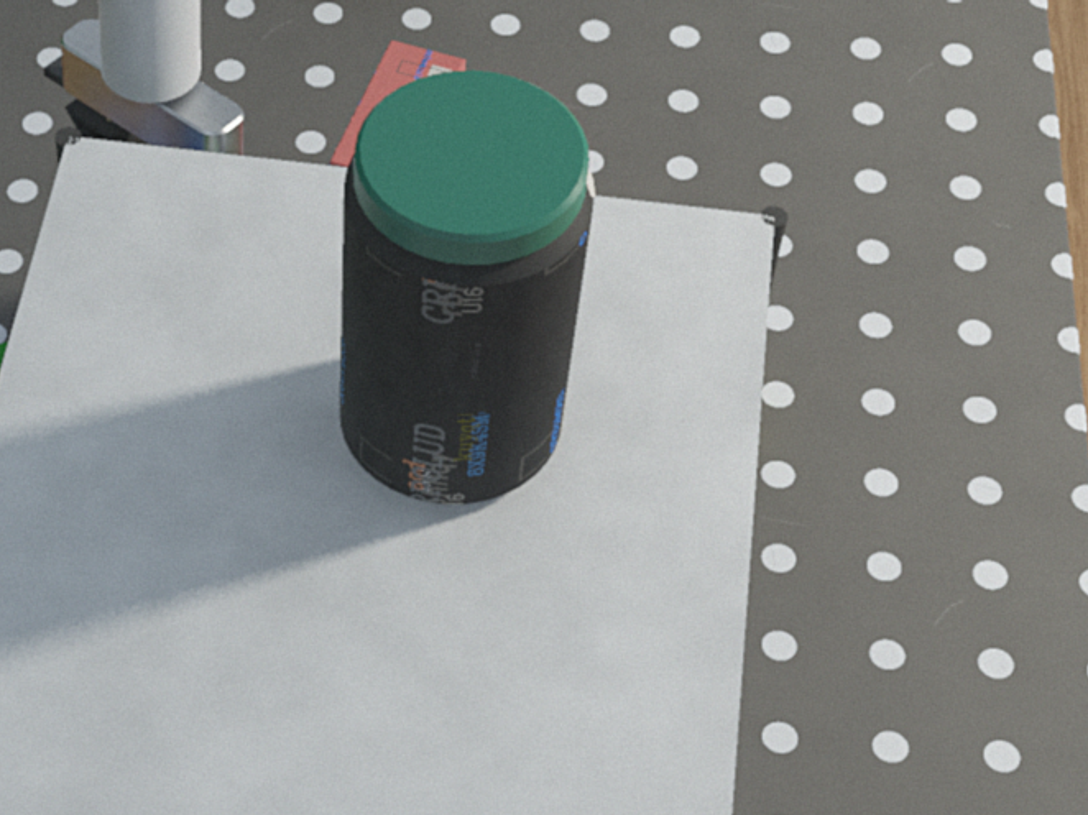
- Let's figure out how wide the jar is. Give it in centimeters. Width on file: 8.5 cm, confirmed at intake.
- 8.5 centimetres
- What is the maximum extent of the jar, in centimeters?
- 16.6 centimetres
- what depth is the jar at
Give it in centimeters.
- 81.9 centimetres
